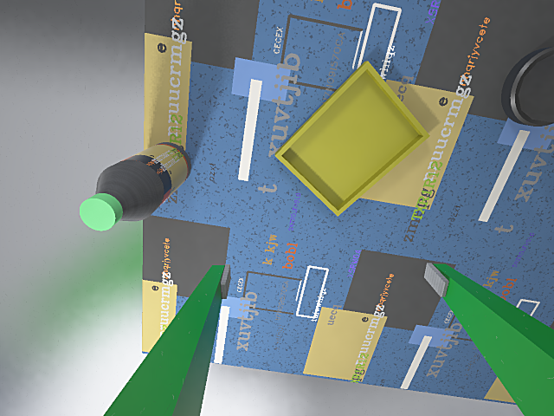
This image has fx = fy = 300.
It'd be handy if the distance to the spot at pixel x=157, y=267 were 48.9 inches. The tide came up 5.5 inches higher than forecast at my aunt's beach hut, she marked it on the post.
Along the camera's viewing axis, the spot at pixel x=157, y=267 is 19.1 inches out.
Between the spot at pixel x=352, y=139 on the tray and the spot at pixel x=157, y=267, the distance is 13.9 inches.
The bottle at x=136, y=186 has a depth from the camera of 11.3 inches.
